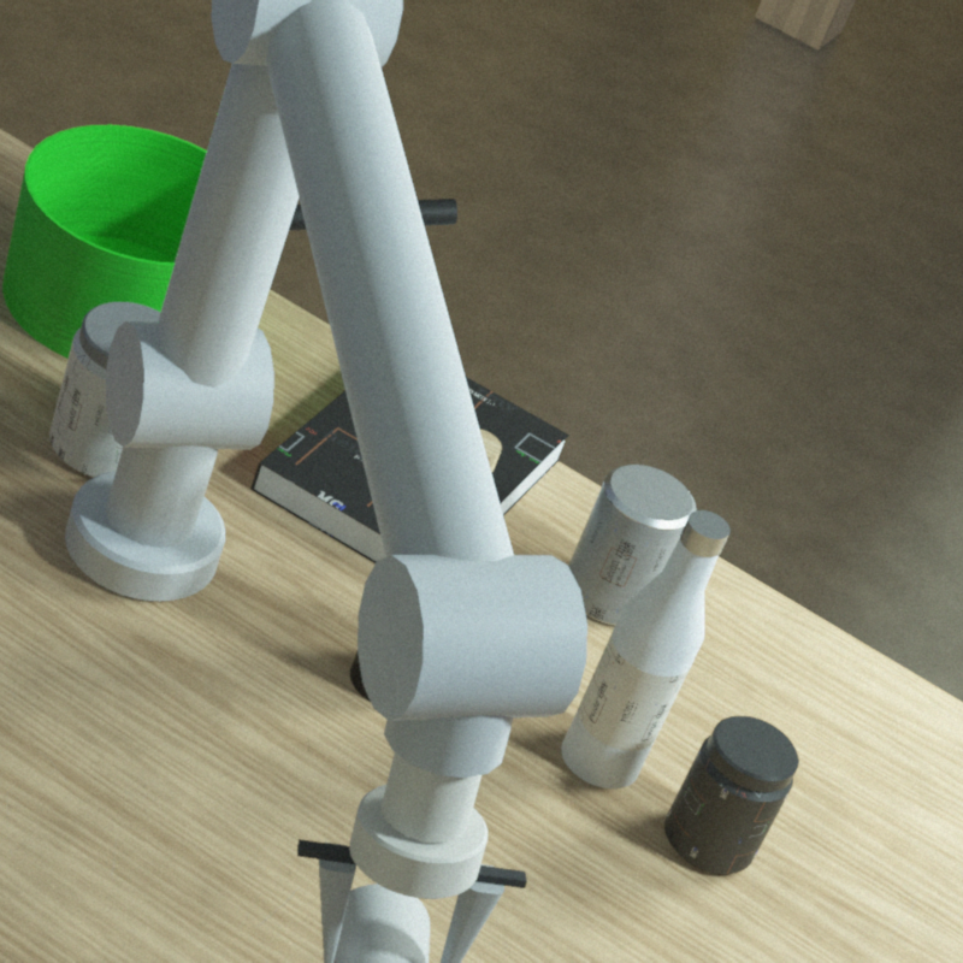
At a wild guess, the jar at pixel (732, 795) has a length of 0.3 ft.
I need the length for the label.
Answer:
0.4 ft.
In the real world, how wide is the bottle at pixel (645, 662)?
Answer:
0.2 ft.
